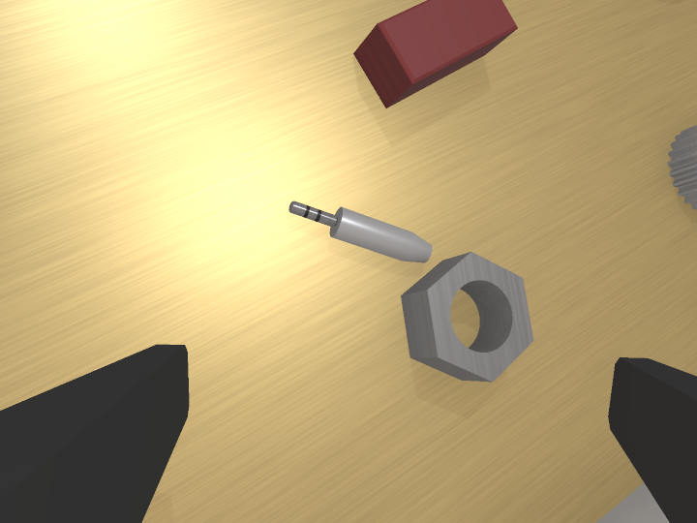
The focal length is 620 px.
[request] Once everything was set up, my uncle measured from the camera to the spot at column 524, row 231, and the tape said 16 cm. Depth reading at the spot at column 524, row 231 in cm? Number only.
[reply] 16
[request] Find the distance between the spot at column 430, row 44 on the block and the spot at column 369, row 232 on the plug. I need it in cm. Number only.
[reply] 4.5
